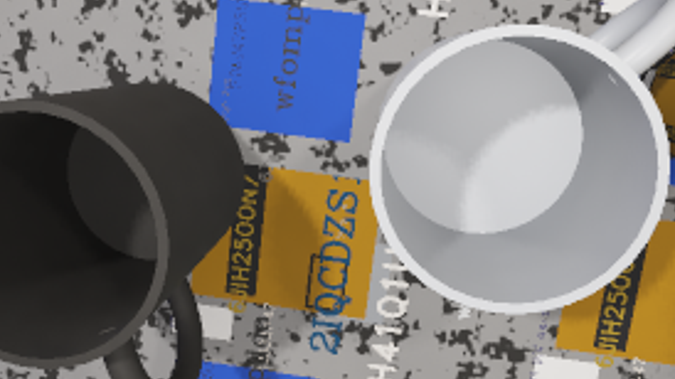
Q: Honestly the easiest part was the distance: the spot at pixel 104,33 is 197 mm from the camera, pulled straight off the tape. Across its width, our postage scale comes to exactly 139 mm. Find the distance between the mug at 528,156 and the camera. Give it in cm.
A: 19.2 centimeters
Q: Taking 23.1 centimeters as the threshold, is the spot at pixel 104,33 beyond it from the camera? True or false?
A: false
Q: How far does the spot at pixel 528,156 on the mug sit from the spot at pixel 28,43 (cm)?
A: 14.7 centimeters
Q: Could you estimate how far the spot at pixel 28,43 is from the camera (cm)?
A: 19.9 centimeters
